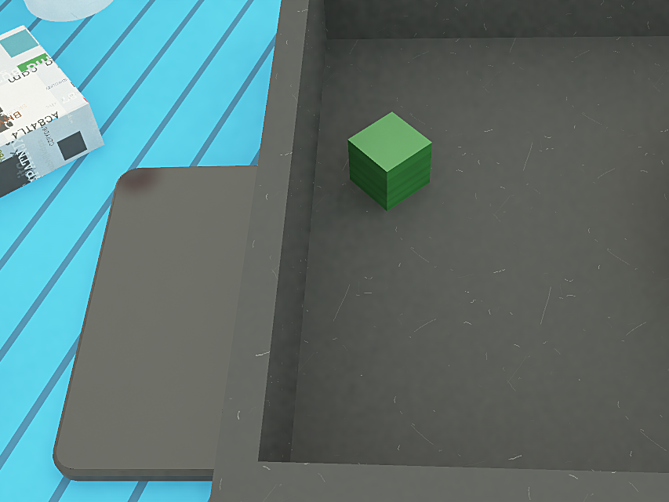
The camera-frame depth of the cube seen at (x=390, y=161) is 15 inches.
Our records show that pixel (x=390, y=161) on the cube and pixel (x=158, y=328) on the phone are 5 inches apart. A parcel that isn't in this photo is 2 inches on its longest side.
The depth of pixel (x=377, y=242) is 15 inches.
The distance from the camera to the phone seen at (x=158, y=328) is 14 inches.
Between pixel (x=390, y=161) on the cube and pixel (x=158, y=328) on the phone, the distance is 5 inches.
